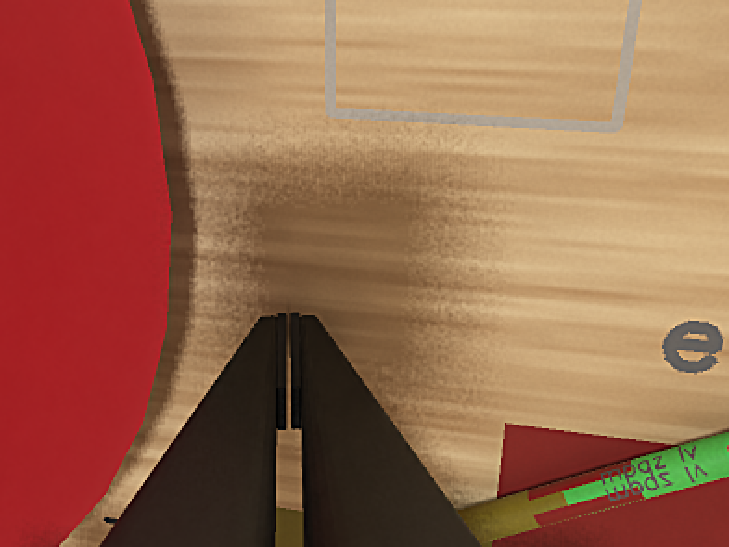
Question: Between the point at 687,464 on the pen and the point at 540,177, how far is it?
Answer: Just about 60 mm.

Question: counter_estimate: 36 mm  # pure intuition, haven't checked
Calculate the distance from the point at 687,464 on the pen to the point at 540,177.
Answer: 60 mm or so.

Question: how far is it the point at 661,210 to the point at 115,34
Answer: That's roughly 93 mm.

